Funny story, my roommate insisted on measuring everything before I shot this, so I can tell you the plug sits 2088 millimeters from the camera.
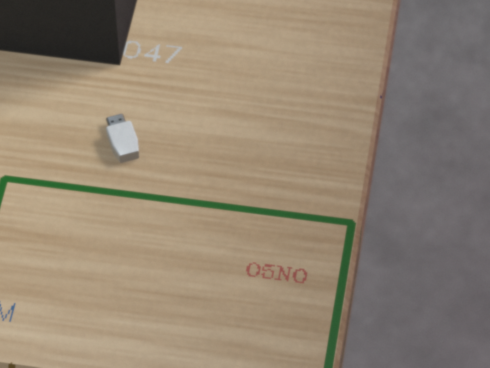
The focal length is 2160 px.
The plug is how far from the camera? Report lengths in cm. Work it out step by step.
Distance: about 208.8 cm (as stated)
Answer: 208.8 cm
